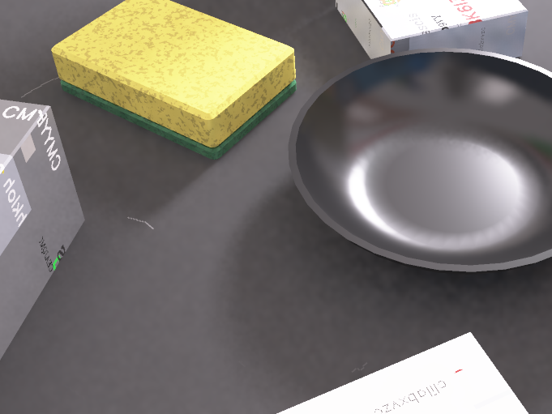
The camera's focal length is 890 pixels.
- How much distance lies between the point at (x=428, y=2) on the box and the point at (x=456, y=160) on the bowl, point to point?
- Just about 9.2 centimeters.
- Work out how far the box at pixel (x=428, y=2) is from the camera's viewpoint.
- Looks like 43 centimeters.
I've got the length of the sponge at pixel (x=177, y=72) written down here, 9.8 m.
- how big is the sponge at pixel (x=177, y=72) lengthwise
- I think there's been a mix-up: it looks like 9.8 centimeters, not 9.8 m.
